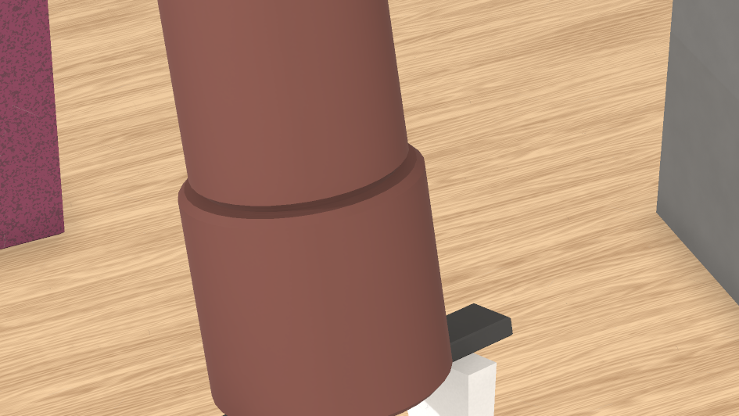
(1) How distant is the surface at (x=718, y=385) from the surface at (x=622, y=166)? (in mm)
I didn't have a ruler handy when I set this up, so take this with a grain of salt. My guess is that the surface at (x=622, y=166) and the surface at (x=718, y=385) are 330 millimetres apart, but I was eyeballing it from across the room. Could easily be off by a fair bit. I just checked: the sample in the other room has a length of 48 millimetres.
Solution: The segment joining the surface at (x=622, y=166) and the surface at (x=718, y=385) has a length of 325 millimetres.
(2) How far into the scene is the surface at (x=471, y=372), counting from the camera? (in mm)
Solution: The surface at (x=471, y=372) sits 805 millimetres from the camera.
